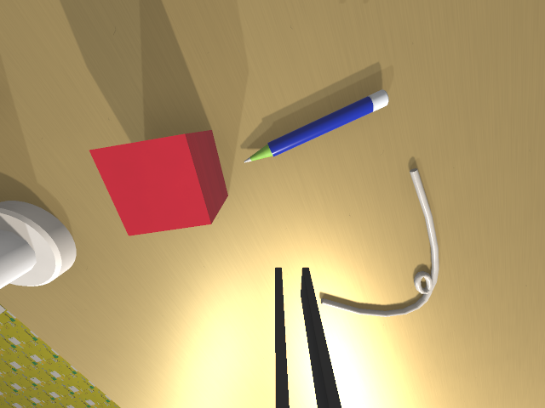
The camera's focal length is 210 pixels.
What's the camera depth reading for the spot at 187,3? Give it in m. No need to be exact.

roughly 0.15 m

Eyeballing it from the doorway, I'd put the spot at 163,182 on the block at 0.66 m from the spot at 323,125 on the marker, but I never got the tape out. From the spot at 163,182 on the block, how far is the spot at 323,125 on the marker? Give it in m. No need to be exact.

roughly 0.12 m

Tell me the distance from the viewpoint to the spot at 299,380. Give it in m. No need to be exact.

roughly 0.31 m

